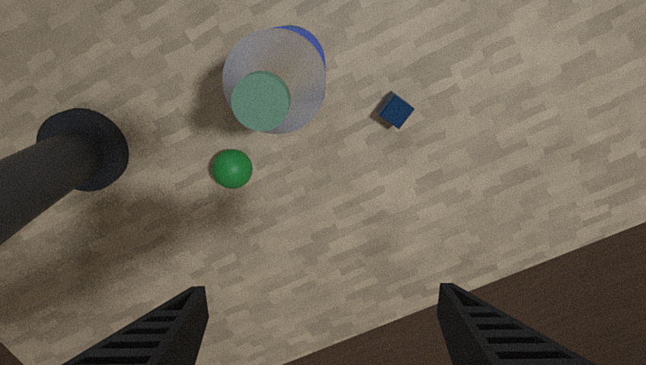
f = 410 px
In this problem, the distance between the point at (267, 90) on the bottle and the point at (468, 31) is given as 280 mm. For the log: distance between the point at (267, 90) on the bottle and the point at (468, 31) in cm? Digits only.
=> 28
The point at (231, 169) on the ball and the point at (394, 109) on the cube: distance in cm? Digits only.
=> 17.5
